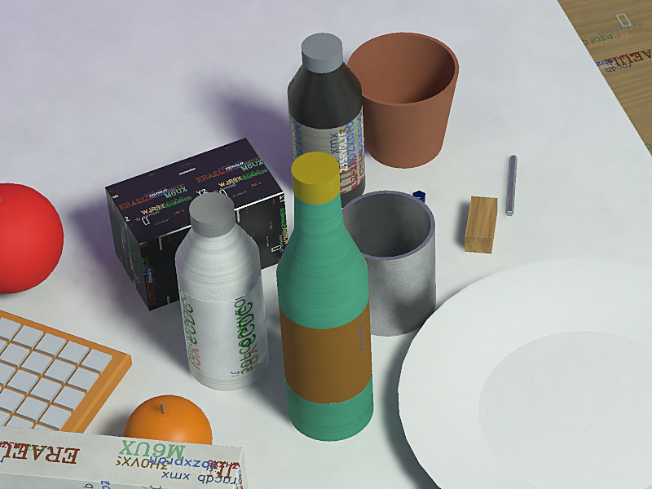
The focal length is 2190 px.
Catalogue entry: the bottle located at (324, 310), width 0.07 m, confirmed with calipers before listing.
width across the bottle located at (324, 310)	0.07 m
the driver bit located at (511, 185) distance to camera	2 m
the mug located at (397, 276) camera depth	1.83 m
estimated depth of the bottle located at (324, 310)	1.69 m
